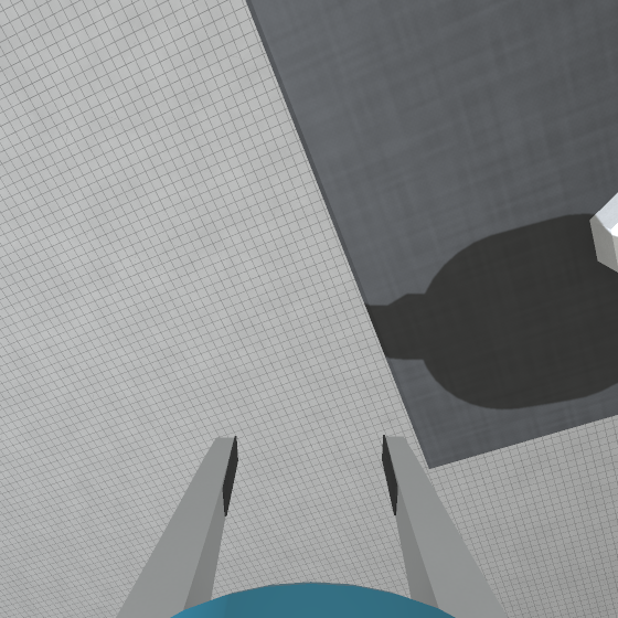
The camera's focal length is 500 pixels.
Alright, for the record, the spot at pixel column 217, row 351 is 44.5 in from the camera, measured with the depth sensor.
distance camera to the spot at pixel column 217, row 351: 44.5 in
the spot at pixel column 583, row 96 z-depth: 7.3 in
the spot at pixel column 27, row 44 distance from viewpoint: 35.8 in
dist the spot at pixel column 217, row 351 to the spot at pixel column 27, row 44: 27.3 in
